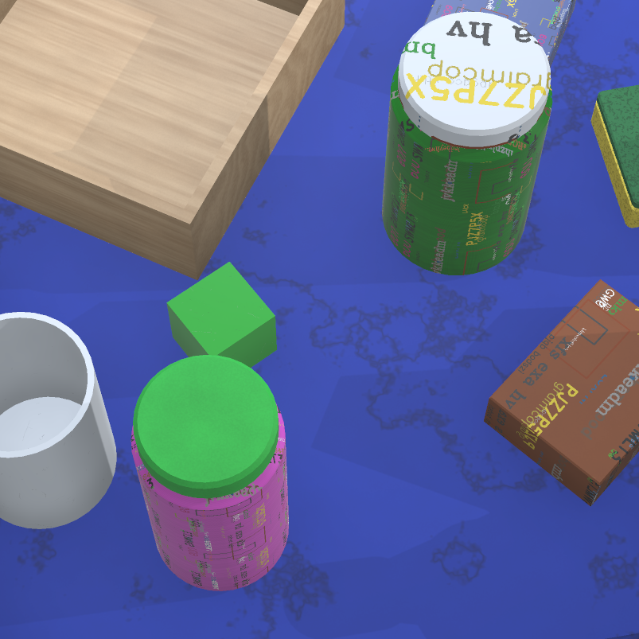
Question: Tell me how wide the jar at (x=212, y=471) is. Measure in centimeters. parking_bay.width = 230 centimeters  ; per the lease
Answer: 6.3 cm

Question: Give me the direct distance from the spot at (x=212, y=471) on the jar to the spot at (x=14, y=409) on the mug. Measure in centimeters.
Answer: 19.3 cm

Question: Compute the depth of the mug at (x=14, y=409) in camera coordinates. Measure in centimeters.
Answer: 81.3 cm

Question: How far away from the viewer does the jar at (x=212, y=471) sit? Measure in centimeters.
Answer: 65.4 cm

